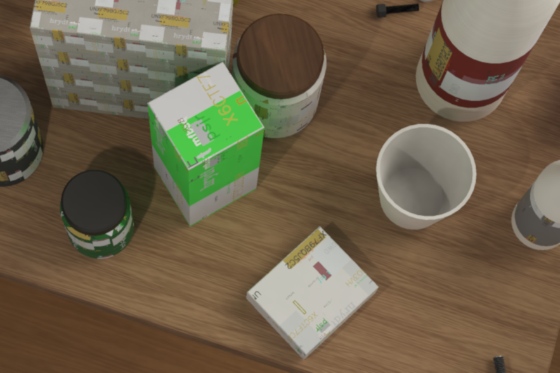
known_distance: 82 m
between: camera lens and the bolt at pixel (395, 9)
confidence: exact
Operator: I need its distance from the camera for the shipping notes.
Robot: Roughly 1.4 m. The 82 m figure must have the wrong number or unit.
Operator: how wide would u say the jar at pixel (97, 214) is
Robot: About 0.06 m.
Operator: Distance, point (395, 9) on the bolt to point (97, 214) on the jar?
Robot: About 0.37 m.
